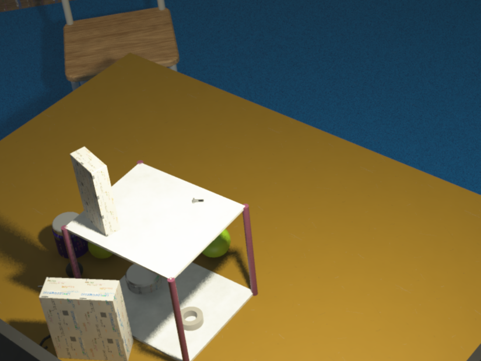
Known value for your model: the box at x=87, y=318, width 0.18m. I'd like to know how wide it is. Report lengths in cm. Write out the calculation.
Actual size = 18.0 cm, as given
So the width is 18.0 cm.
